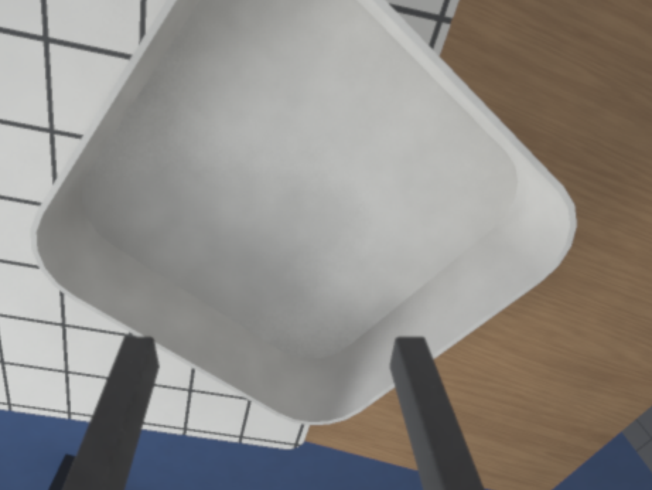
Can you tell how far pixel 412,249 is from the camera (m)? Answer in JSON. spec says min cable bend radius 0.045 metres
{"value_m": 0.257}
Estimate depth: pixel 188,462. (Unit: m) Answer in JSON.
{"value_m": 1.309}
